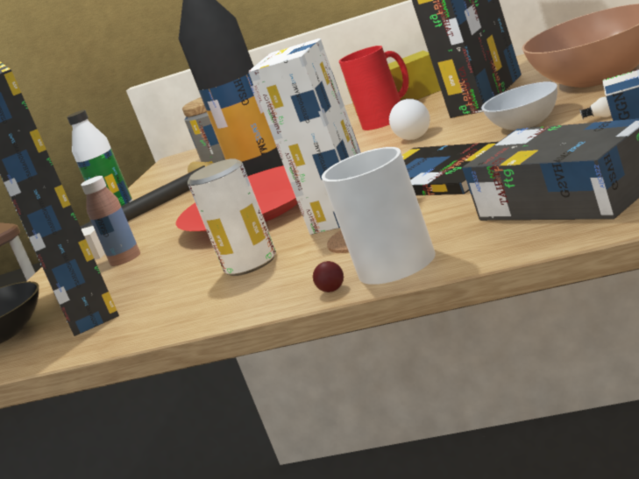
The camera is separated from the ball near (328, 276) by 45.1 inches.
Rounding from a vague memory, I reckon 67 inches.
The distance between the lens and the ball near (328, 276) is 45.1 inches.
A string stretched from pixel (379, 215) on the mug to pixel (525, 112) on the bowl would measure 15.7 inches.
